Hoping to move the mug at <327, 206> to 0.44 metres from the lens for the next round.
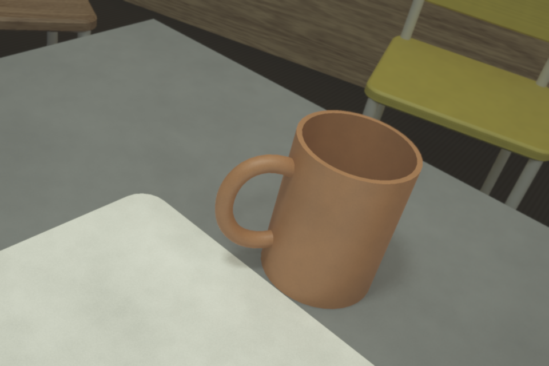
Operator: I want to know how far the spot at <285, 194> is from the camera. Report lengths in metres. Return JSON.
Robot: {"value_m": 0.341}
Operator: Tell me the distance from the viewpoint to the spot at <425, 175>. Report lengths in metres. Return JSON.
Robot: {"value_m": 0.504}
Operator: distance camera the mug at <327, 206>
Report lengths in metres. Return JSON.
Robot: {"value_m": 0.319}
